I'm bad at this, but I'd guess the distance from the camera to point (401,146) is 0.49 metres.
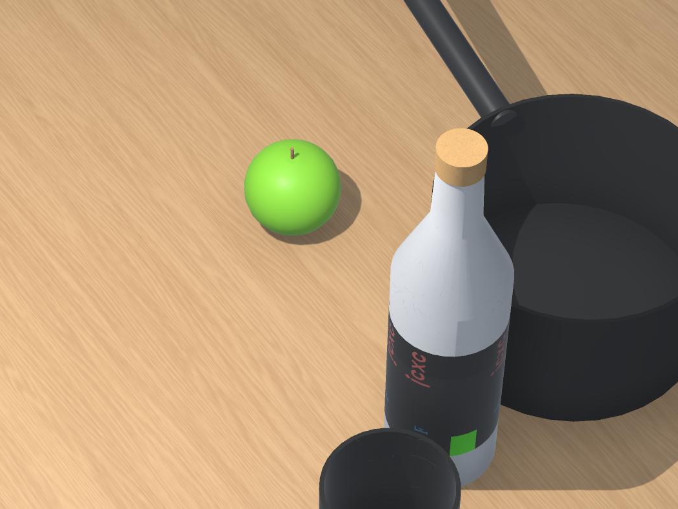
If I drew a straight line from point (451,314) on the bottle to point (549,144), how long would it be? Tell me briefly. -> ~0.29 metres
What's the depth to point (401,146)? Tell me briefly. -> I'd say 1.72 metres.
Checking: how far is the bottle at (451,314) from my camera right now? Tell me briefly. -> About 1.38 metres.
